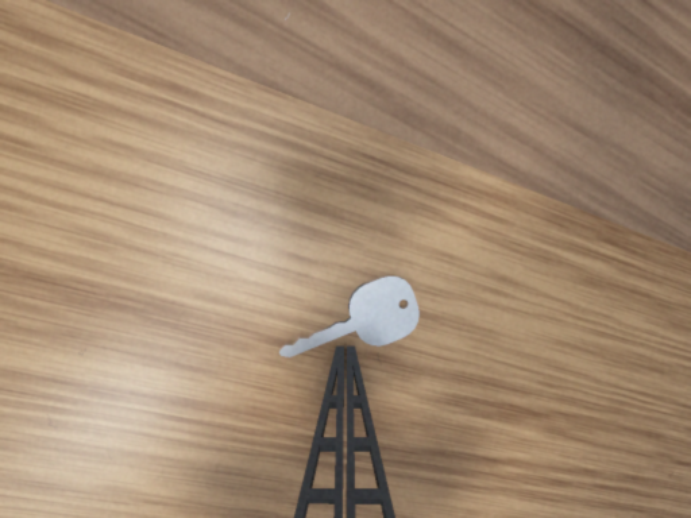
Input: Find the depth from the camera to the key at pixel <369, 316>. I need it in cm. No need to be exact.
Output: The depth is 13 centimetres.
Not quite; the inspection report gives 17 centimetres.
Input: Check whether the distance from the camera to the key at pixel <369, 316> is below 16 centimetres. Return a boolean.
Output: false
